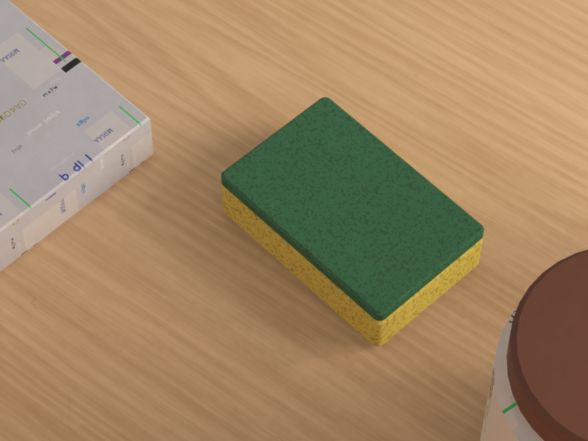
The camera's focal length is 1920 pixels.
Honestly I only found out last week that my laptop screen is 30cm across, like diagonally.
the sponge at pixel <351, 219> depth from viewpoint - 73.8cm.
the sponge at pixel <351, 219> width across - 6.2cm.
